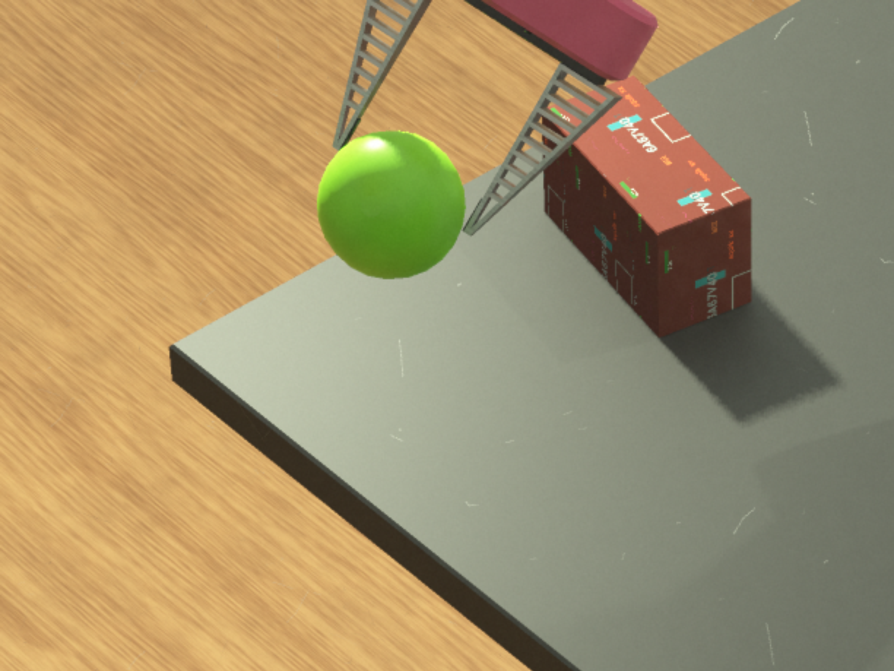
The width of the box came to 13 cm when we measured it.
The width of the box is 13 cm.
